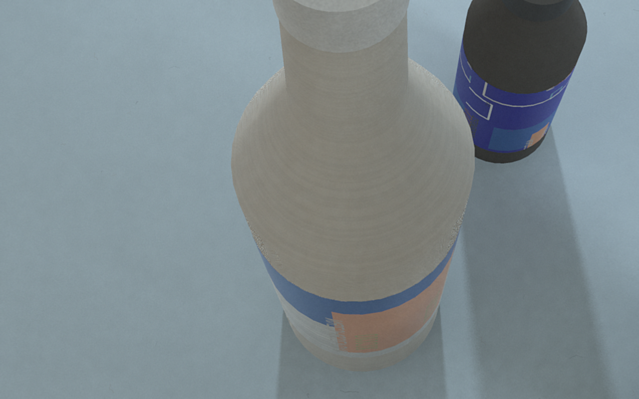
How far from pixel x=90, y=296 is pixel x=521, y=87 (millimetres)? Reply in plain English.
My estimate is 234 mm.

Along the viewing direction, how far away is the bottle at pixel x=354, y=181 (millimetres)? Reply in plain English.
Close to 260 mm.

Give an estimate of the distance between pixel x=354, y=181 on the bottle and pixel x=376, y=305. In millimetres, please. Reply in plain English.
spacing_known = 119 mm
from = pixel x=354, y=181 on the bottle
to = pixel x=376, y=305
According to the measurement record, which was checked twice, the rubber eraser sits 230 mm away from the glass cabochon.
I'll go with the given 119 mm.

